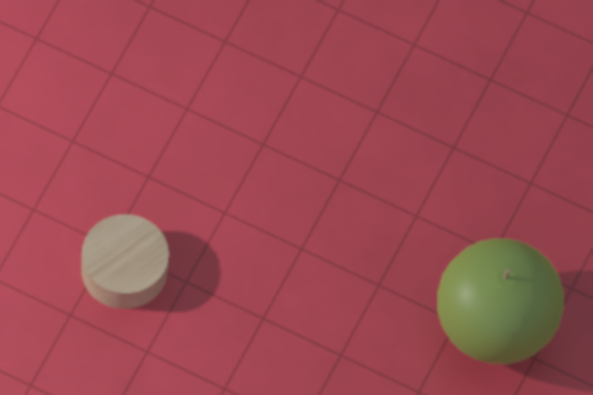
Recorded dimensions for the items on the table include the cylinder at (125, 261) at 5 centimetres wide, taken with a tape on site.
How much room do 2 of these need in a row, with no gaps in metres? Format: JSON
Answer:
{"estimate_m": 0.1}
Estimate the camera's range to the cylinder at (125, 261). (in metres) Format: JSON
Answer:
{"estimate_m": 3.02}
